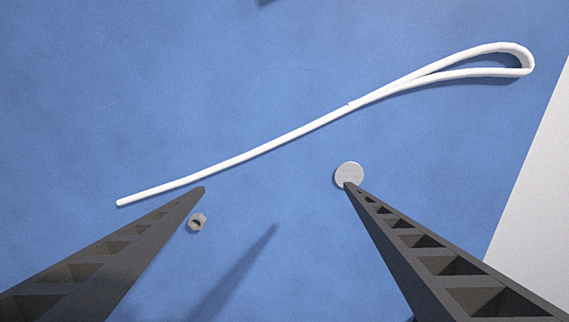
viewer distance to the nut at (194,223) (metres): 0.184
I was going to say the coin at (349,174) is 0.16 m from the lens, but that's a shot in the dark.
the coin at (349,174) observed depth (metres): 0.167
